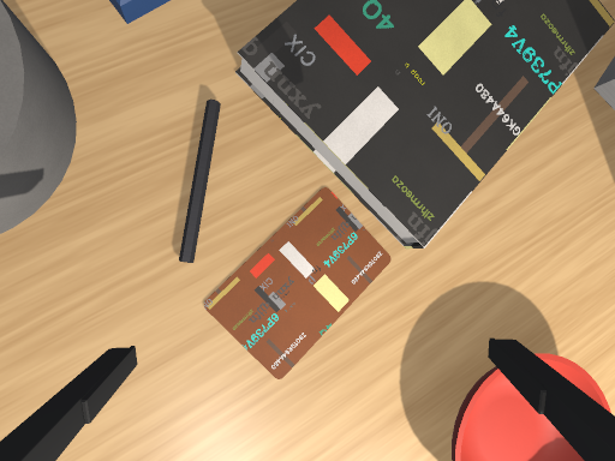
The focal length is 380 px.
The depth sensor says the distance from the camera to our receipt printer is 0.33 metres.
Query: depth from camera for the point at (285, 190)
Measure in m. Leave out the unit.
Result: 0.19
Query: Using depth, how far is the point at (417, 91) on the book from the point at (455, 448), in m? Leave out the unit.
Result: 0.17
